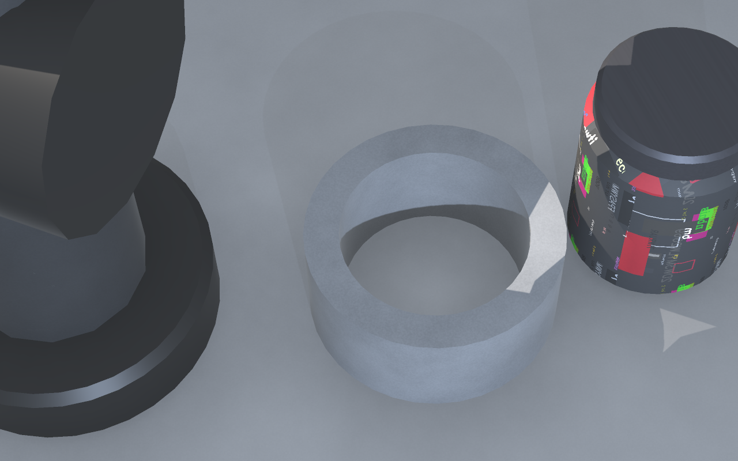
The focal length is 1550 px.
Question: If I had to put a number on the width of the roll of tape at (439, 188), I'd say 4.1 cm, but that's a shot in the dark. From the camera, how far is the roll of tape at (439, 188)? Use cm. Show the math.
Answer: Physical span ≈ 10.1 cm
Opposite edges: (307, 275), (565, 252)
Apparent span = √((565 − 307)² + (275 − 252)²) = 259 px
Distance = focal length × physical span ÷ apparent span = 1550 × 10.1 ÷ 259 = 60.4 cm
